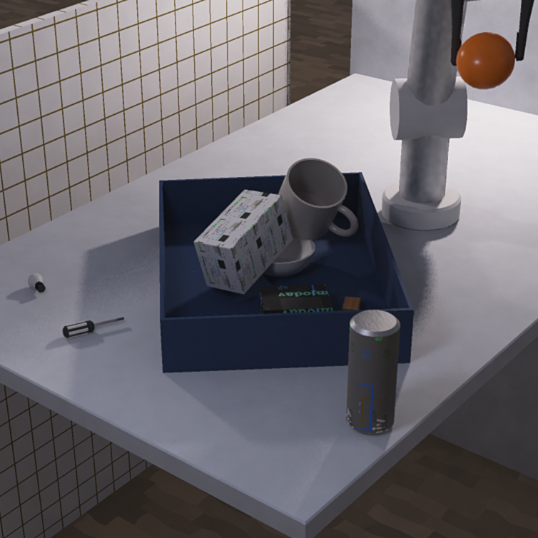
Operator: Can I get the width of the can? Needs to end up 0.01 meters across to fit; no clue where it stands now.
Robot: ~0.05 meters
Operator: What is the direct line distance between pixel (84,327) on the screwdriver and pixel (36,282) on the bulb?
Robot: ~0.14 meters
